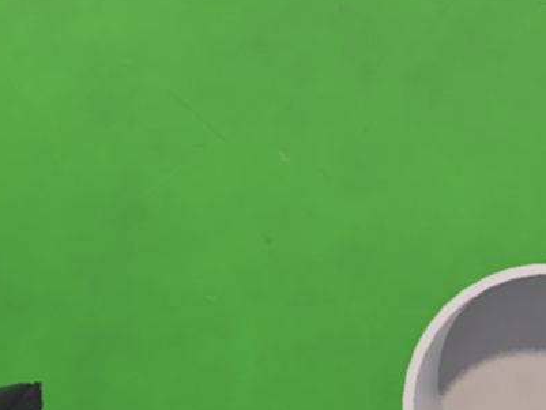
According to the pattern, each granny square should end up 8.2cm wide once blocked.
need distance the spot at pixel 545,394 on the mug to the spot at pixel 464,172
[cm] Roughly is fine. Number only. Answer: 9
